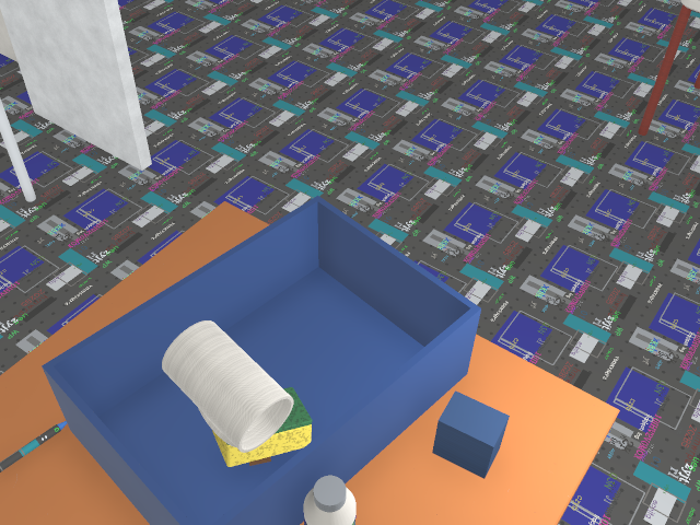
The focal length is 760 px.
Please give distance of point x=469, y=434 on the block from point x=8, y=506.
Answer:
roughly 19 inches
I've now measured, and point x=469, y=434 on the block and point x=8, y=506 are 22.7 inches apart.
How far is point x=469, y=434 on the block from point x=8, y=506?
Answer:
22.7 inches
